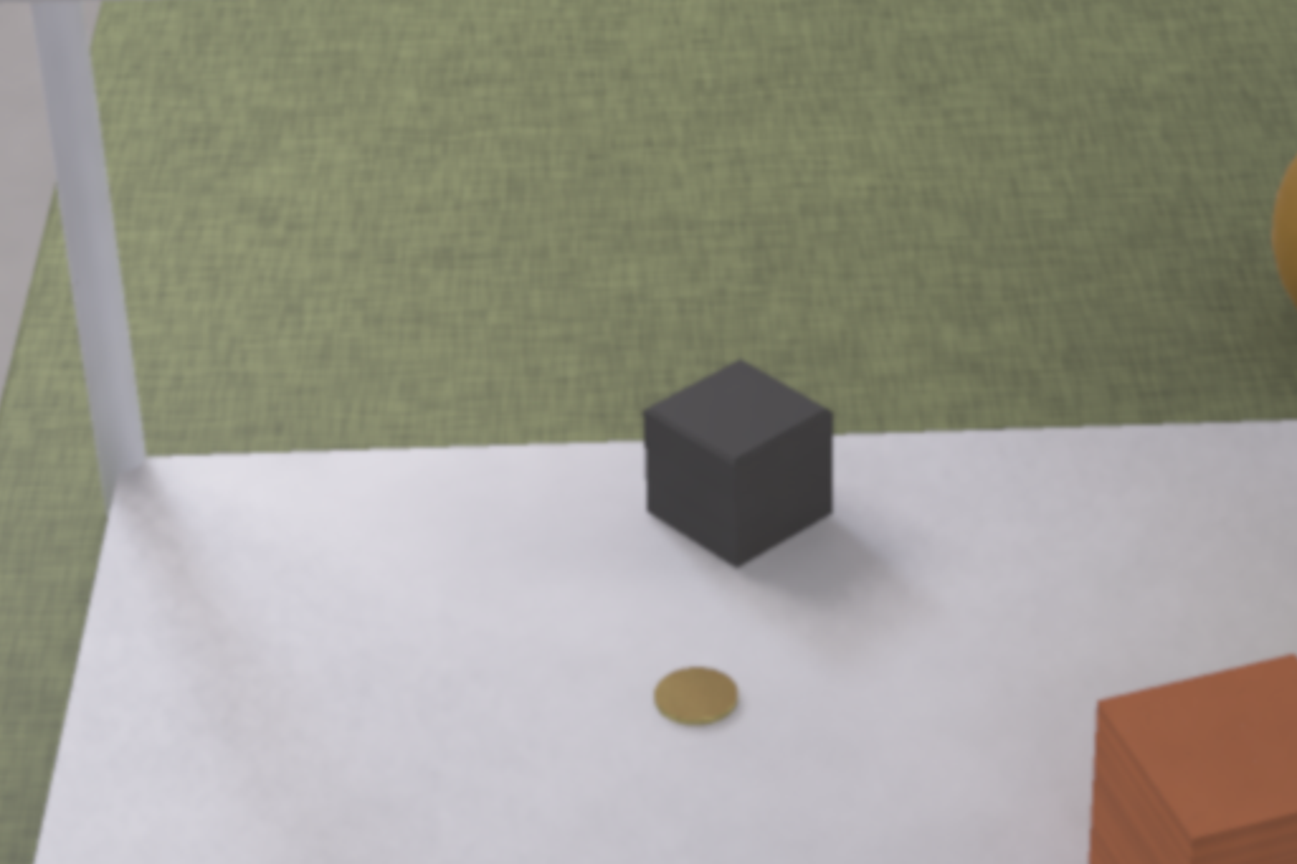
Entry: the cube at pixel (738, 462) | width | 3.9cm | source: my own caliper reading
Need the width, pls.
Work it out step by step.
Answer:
Physical size = 3.9 cm (from the question)
There's nothing to calculate: the width is 3.9 cm.
